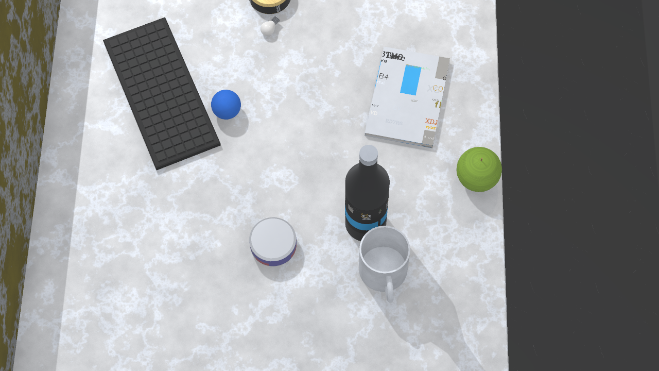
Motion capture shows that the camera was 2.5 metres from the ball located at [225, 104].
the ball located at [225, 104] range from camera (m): 2.5
